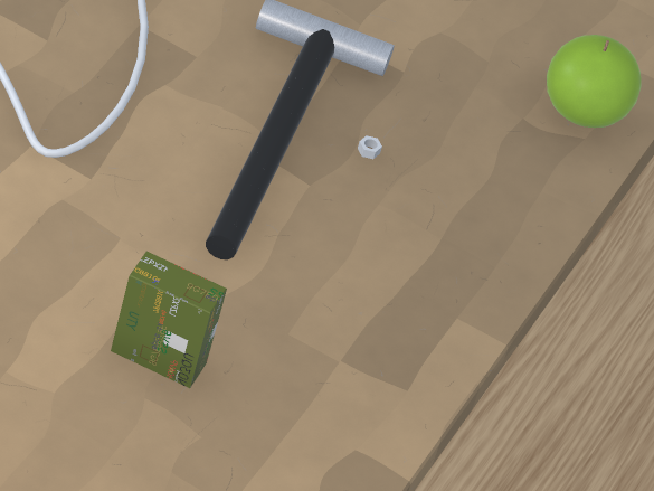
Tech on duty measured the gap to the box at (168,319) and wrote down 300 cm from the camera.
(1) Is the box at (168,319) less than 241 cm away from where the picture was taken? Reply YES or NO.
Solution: NO
